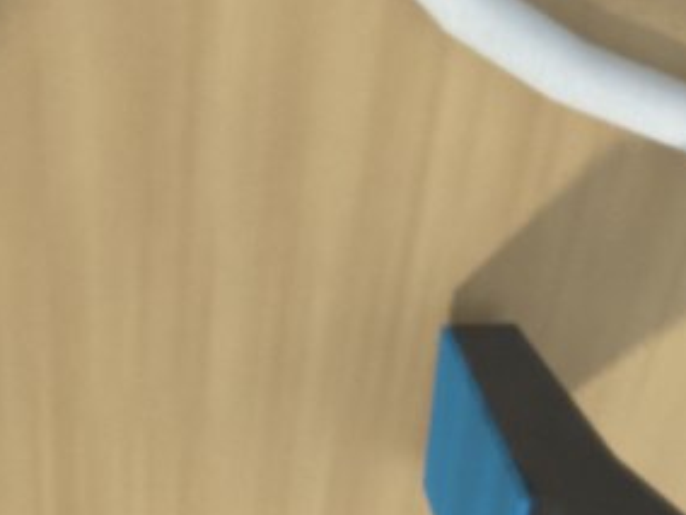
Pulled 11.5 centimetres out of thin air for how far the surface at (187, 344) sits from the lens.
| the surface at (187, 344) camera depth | 11.8 centimetres |
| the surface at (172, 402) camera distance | 12.2 centimetres |
